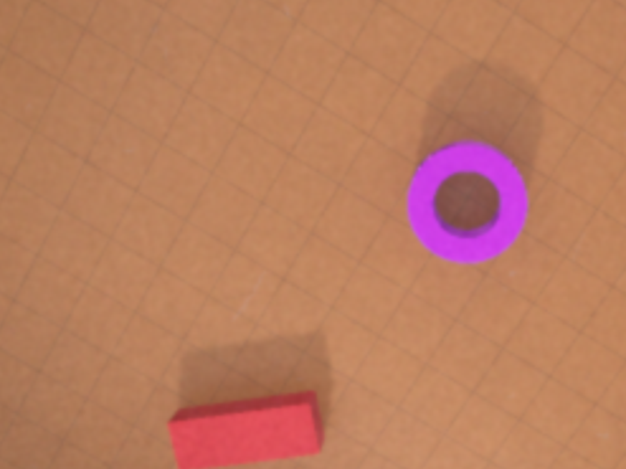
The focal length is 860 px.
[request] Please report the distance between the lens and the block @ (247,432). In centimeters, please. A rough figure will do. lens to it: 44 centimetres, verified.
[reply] 44 centimetres
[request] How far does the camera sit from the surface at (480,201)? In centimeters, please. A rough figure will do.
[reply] 41 centimetres
